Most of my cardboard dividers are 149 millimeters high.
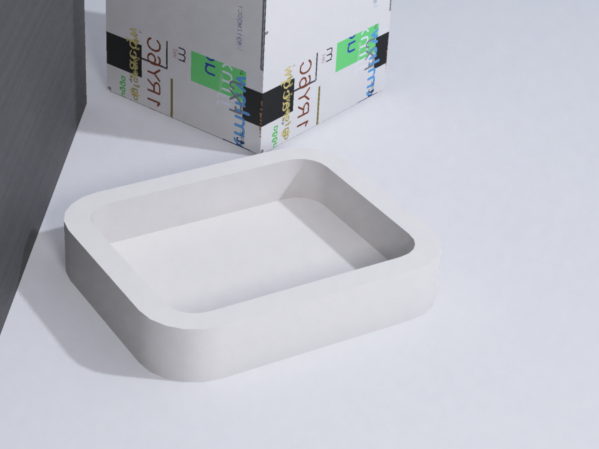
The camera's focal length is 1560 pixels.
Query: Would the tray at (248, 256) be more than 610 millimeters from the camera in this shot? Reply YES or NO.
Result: NO
